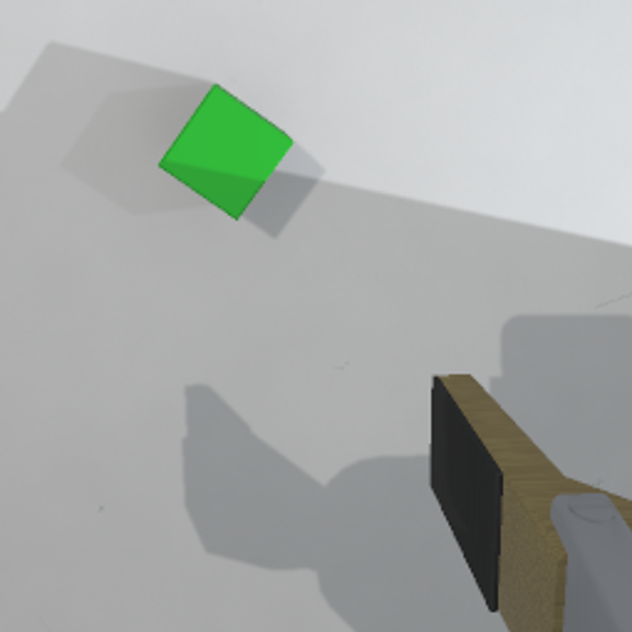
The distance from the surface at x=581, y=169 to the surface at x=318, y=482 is 5.2 inches.
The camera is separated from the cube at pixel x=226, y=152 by 6.8 inches.
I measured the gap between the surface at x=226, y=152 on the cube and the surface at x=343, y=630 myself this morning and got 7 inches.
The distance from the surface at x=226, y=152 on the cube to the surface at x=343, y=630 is 7 inches.
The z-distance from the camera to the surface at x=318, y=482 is 9.5 inches.
